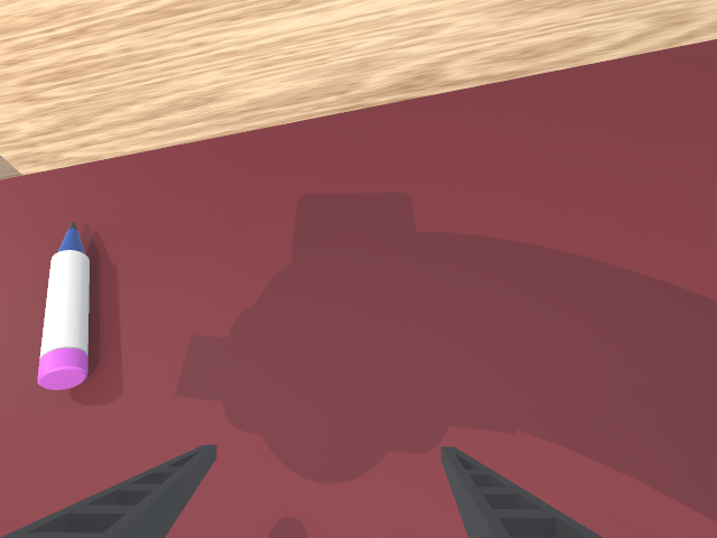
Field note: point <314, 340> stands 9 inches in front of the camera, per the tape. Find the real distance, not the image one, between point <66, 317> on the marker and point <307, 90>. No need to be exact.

22 inches

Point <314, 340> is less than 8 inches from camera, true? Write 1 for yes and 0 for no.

0

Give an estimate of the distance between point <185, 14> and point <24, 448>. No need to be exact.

24 inches

